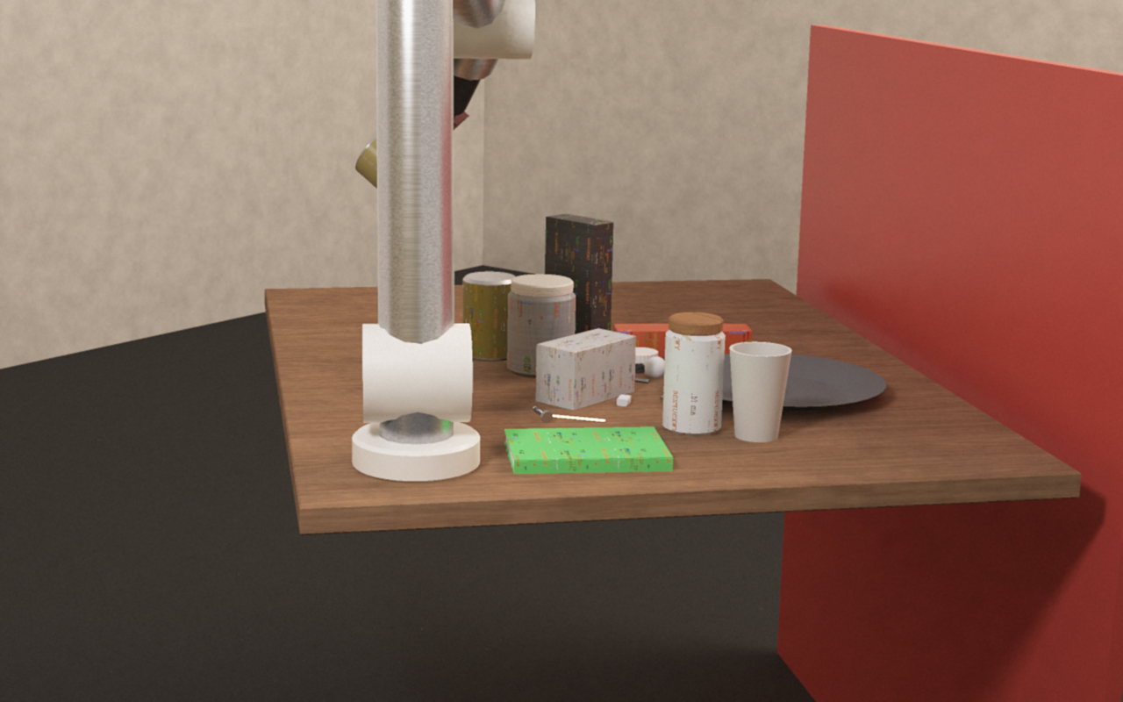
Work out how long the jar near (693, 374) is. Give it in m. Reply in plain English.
It measures roughly 0.14 m.

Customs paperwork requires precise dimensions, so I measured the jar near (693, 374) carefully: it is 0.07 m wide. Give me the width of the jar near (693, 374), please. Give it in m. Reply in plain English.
0.07 m

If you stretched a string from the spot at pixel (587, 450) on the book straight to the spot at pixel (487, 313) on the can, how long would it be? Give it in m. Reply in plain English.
I get 0.49 m.

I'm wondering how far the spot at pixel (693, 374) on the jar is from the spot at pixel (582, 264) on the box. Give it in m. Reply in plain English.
I get 0.43 m.

